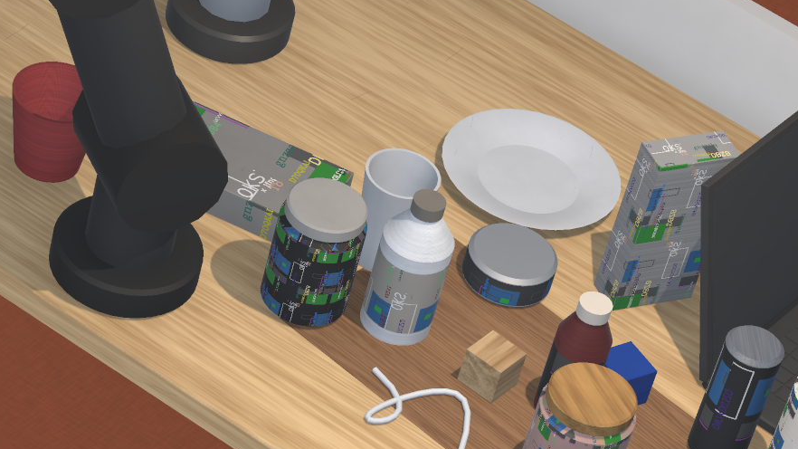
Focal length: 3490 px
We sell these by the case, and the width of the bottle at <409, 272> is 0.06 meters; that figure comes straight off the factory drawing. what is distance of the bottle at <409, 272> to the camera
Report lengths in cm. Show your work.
Physical size ≈ 6.0 cm (as stated)
Opposite edges: (375, 256), (445, 276)
Size in the image = √((445 - 375)² + (276 - 256)²) = 73 px
Depth = focal length × physical size / size in the image = 3490 × 6.0 / 73 = 286.8 cm
